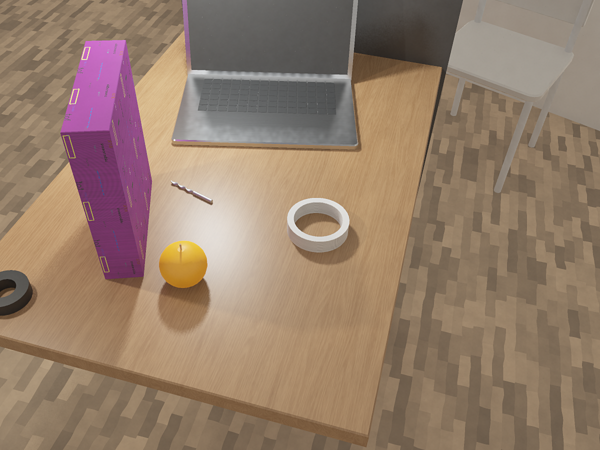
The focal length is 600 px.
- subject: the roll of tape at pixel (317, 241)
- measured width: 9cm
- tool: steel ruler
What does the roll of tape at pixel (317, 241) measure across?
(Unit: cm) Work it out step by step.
Actual span = 9.0 cm (as stated)
Answer: 9.0 cm
